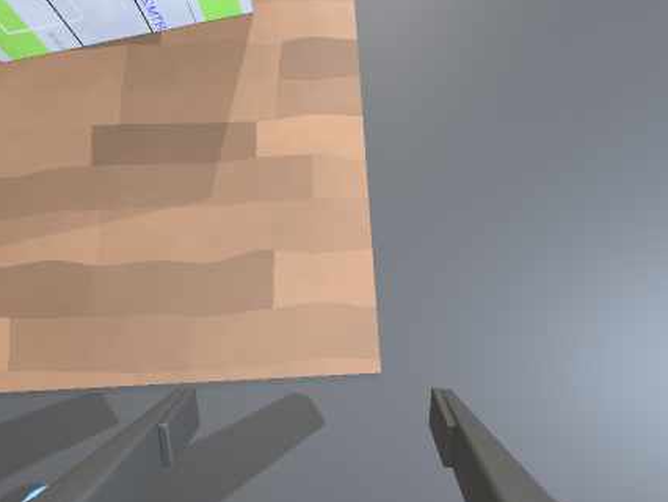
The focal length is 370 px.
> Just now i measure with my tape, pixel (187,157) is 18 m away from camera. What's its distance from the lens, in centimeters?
Roughly 18.5 cm. The 18 m figure must have the wrong number or unit.
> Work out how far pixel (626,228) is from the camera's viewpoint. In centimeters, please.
The camera is 16.2 cm from pixel (626,228).
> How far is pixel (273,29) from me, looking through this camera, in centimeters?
I'd estimate 21.1 cm.
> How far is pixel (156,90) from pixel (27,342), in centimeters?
13.2 cm or so.
